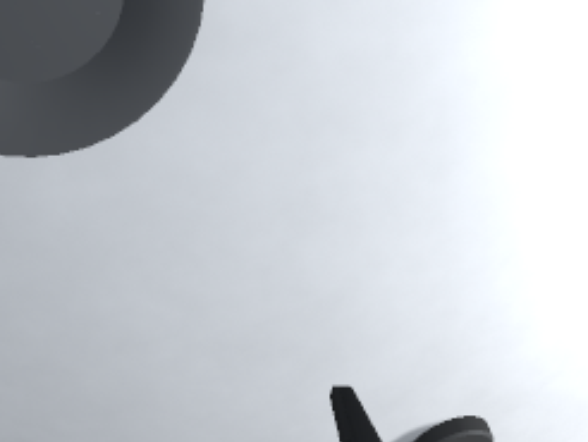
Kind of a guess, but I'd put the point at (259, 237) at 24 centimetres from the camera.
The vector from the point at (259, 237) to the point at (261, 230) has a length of 0.5 centimetres.
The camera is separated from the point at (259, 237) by 34.4 centimetres.
